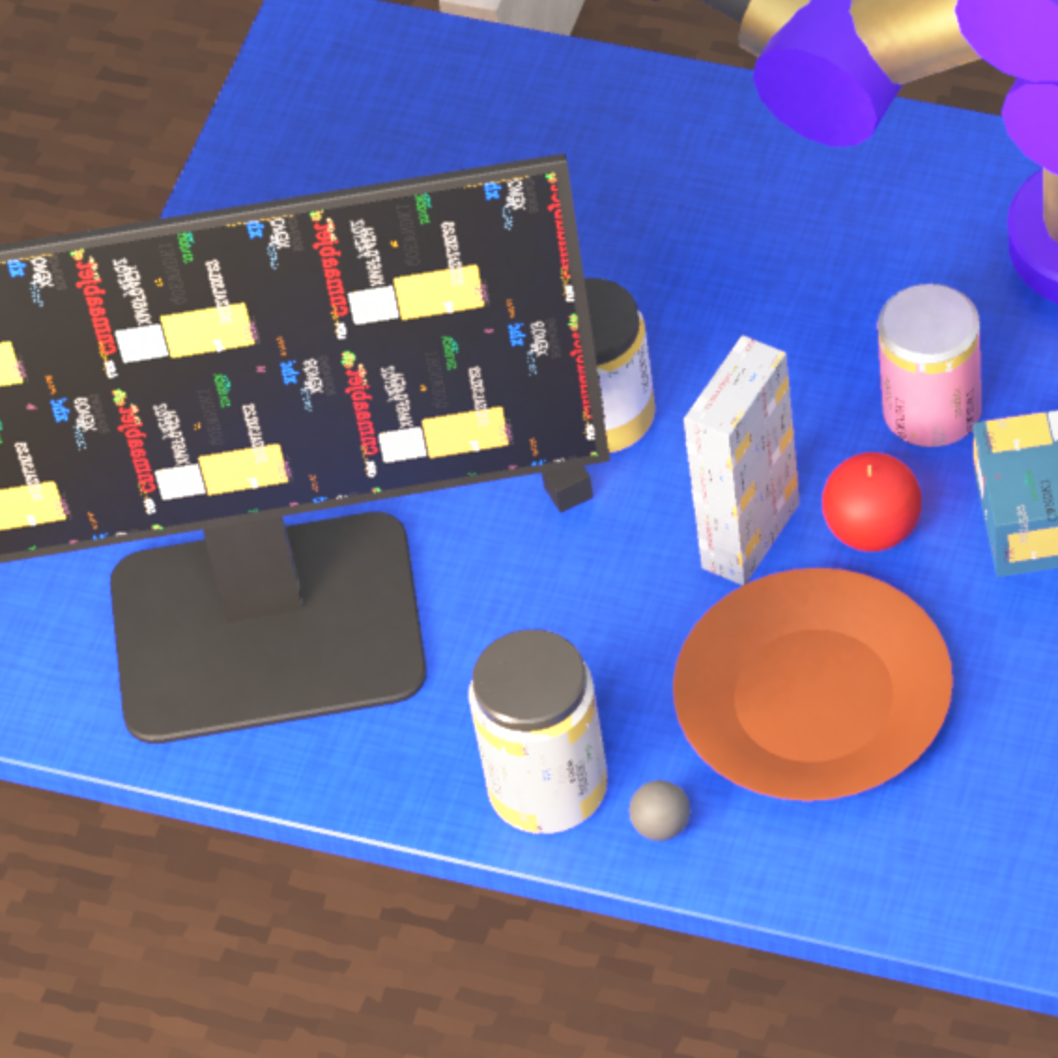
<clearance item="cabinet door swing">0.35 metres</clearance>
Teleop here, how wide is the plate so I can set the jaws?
I'd put it at 0.2 metres.
